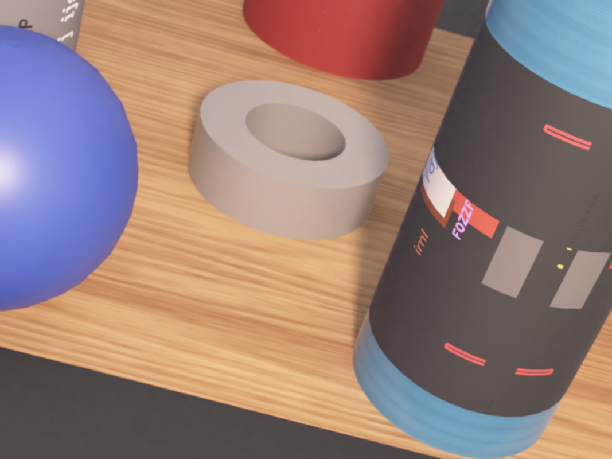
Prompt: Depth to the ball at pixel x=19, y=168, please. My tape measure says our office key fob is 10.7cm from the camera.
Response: The ball at pixel x=19, y=168 sits about 23.6cm away.

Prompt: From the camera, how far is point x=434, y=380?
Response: Around 27.1cm.

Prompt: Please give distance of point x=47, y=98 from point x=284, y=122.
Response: roughly 13.3cm

